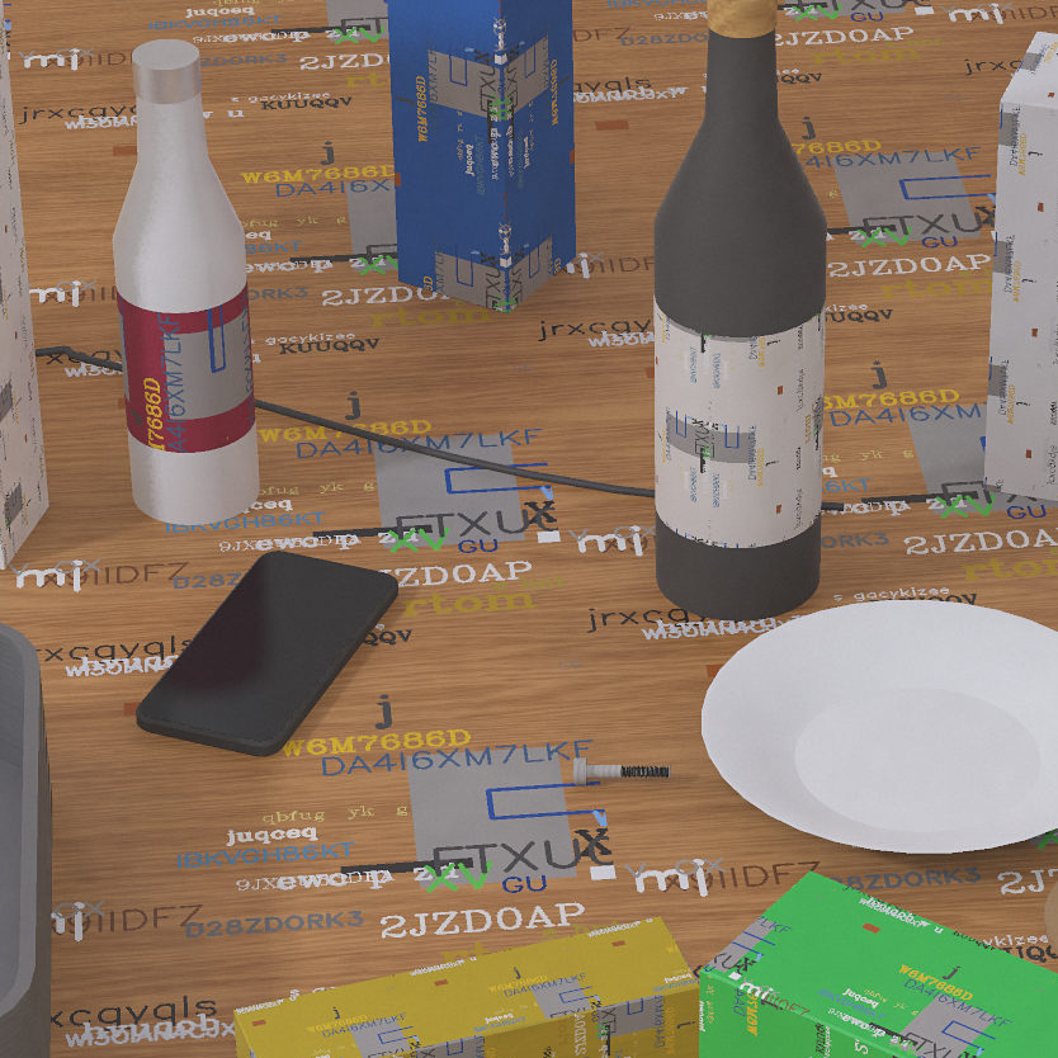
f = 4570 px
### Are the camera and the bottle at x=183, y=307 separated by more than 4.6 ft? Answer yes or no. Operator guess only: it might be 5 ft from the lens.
yes

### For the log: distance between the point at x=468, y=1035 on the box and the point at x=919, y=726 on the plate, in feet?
1 ft

